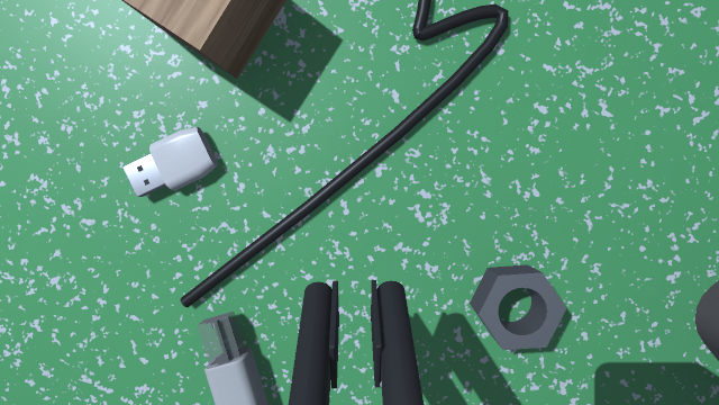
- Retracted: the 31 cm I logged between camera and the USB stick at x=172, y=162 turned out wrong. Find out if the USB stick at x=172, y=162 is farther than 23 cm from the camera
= no
